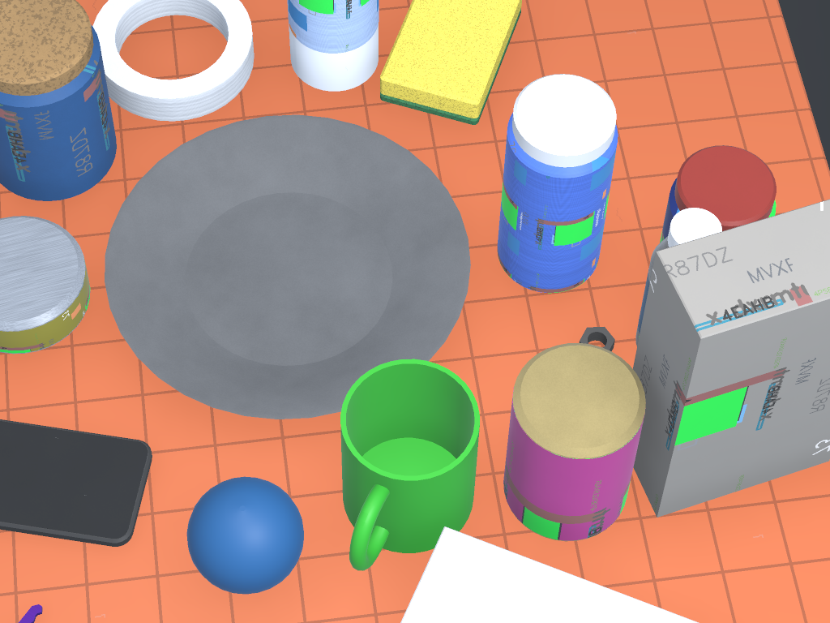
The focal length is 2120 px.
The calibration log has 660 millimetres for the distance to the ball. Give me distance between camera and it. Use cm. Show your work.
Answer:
Distance ≈ 66.0 cm (your figure)
So the depth is 66.0 cm.
